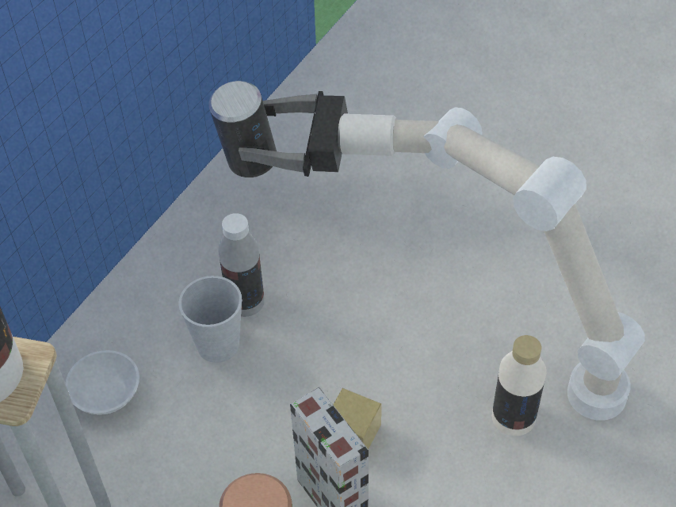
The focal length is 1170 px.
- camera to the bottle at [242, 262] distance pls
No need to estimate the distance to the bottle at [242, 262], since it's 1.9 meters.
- It's 1.9 meters away.
